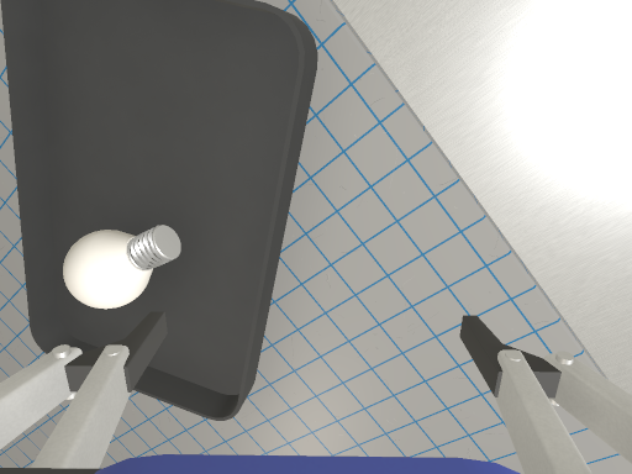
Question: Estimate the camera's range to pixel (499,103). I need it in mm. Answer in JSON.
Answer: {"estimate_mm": 848}

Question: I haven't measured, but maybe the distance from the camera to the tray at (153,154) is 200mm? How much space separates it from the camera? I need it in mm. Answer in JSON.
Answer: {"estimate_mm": 296}

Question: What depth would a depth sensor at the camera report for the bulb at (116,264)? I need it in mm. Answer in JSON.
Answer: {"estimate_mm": 280}

